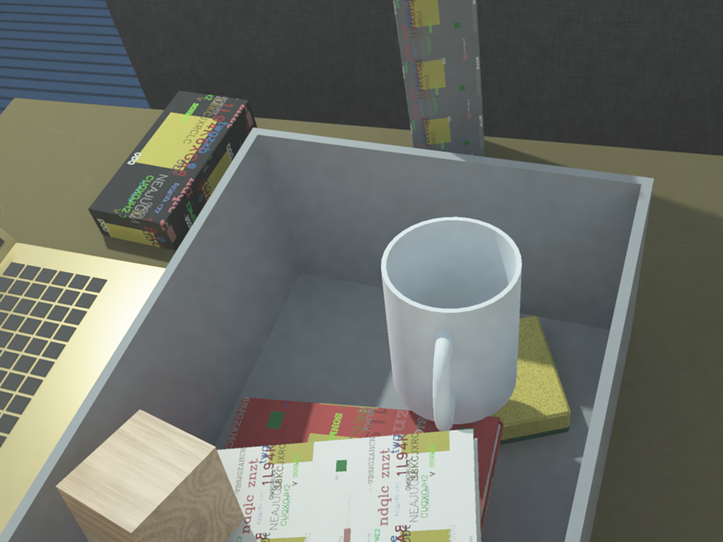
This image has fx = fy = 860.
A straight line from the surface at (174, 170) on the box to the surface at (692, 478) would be 546 mm long.
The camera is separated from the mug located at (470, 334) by 514 mm.
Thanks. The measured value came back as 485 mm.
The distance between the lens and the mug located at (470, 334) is 485 mm.
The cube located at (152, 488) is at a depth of 430 mm.
